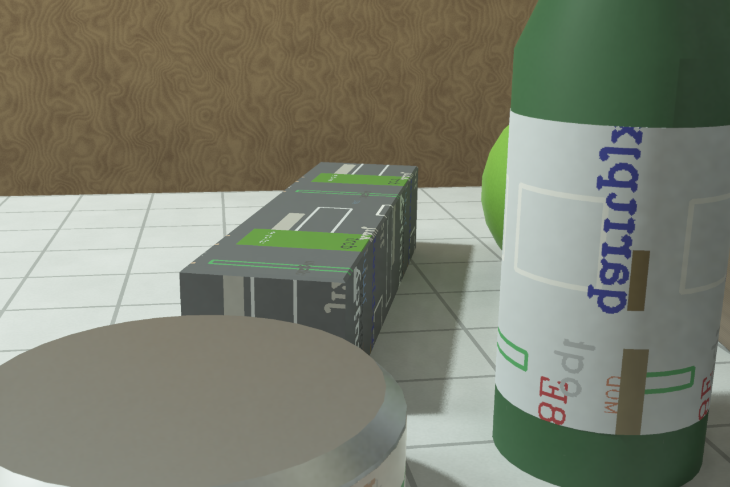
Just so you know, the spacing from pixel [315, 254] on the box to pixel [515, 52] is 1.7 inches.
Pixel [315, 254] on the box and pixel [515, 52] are 1.7 inches apart.
